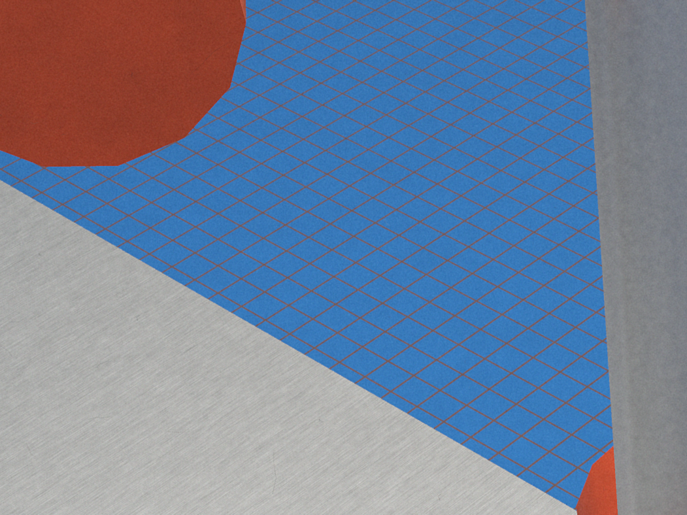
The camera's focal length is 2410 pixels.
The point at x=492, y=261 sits 295.7 centimetres from the camera.
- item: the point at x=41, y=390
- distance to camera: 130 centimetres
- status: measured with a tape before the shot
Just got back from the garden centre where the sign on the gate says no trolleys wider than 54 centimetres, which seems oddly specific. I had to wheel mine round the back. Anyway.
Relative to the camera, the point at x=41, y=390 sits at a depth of 130 centimetres.
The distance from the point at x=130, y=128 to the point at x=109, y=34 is 3.5 centimetres.
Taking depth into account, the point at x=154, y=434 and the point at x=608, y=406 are 155.2 centimetres apart.
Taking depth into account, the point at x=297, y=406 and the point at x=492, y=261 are 172.3 centimetres apart.
